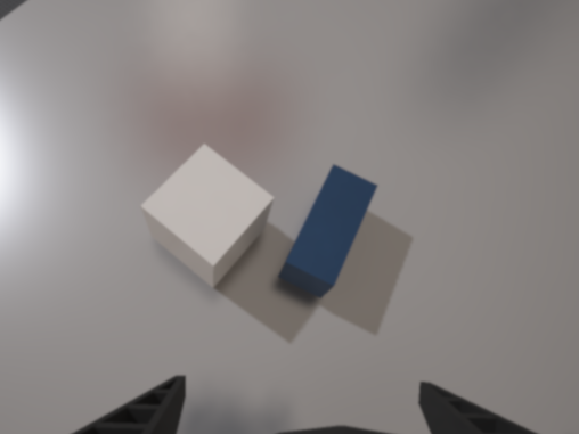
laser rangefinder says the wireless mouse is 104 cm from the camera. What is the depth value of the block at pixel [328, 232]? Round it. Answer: 25 cm
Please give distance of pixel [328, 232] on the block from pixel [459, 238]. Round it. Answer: 10 cm
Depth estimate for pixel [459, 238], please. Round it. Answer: 30 cm
